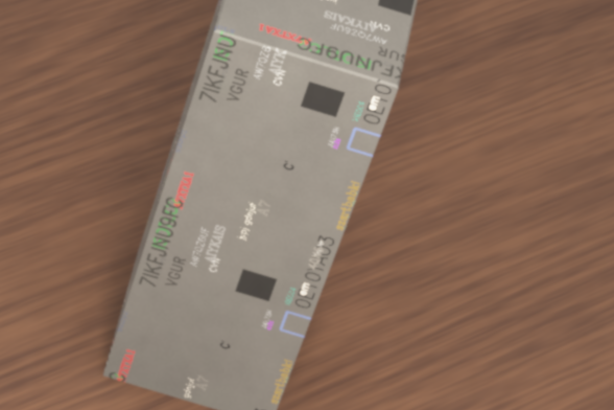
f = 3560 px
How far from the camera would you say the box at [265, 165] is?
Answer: 1.33 metres
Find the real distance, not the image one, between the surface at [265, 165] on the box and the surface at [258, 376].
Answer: 0.11 metres
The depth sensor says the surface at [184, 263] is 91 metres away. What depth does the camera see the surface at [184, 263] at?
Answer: It looks closer to 1.37 metres, so I'd double-check that 91 metres.
